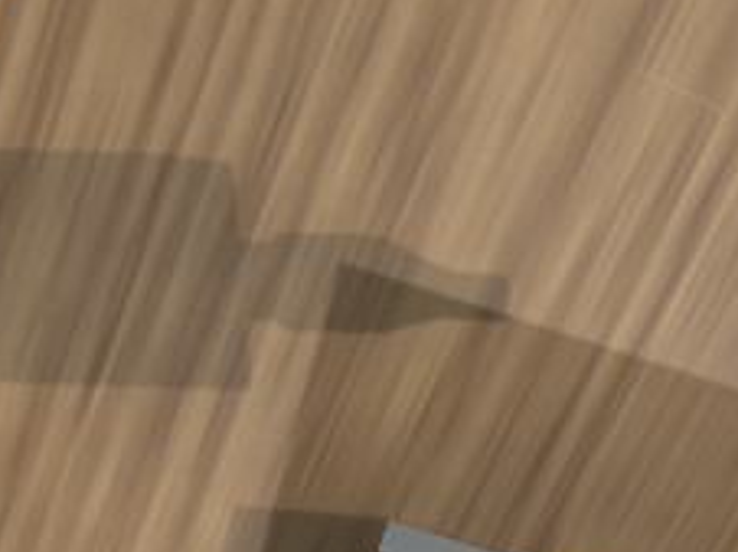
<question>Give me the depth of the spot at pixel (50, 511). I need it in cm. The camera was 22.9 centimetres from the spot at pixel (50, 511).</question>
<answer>22.9 centimetres.</answer>
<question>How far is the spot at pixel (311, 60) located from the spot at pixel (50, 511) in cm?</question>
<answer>9.7 centimetres.</answer>
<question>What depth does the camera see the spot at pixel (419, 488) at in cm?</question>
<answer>21.4 centimetres.</answer>
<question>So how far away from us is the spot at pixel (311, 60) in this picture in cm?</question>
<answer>19.5 centimetres.</answer>
